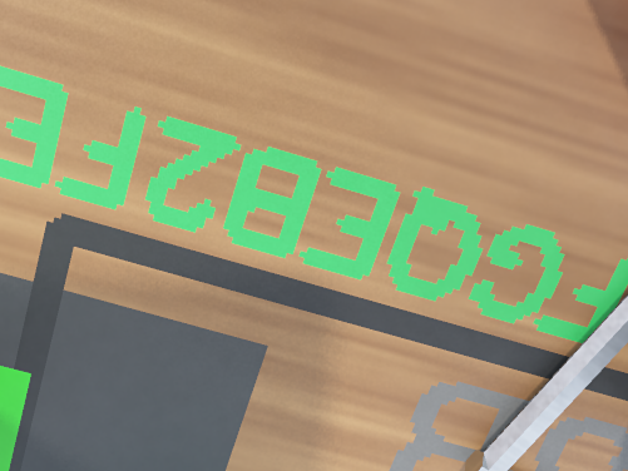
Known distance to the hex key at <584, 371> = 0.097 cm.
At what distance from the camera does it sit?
About 0.097 metres, going by the photo. Is 0.097 cm a typo?

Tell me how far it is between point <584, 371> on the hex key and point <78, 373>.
About 0.064 metres.

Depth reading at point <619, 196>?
About 0.092 metres.

